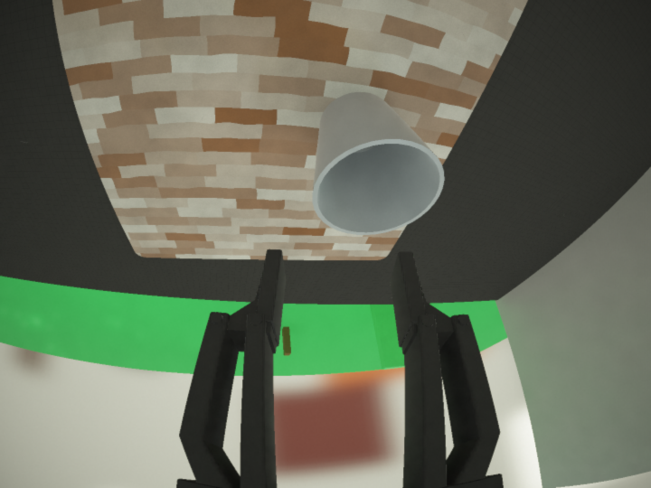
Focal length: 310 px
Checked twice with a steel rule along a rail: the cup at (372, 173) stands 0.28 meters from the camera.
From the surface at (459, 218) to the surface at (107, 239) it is 0.509 meters.
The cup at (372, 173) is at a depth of 0.28 meters.
